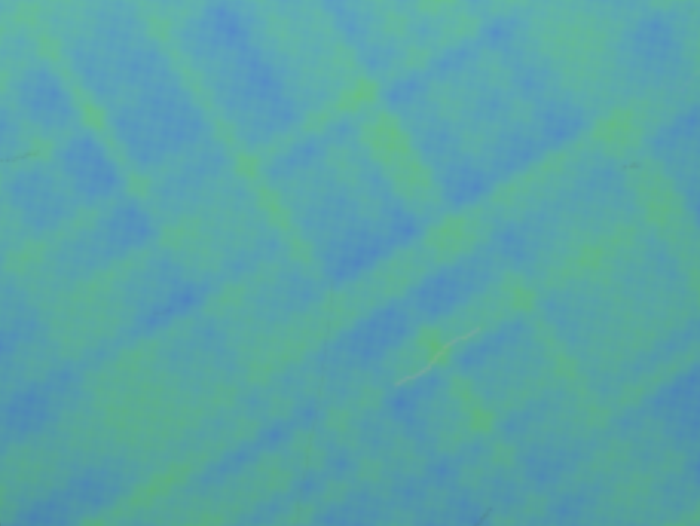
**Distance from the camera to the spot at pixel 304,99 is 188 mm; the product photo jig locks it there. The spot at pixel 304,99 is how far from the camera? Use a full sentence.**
In camera coordinates, the spot at pixel 304,99 has a depth of 188 mm.

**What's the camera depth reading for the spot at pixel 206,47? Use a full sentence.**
Seen from the camera, the spot at pixel 206,47 lies at a depth of 188 mm.

